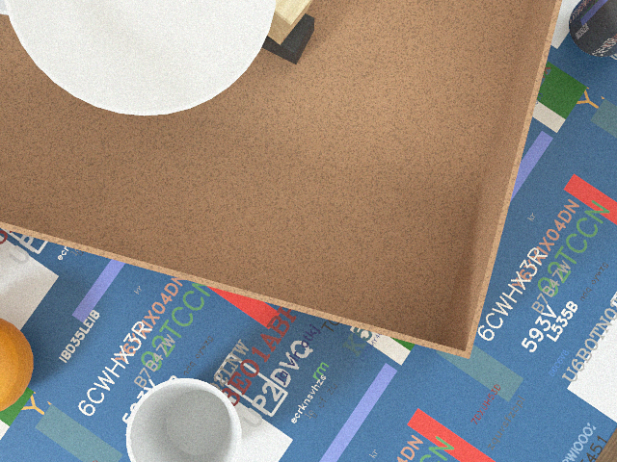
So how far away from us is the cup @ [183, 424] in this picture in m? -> 0.692
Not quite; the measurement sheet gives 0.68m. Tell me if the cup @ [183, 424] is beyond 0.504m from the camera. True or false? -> true
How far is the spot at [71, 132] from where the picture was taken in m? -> 0.703
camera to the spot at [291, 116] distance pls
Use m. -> 0.705
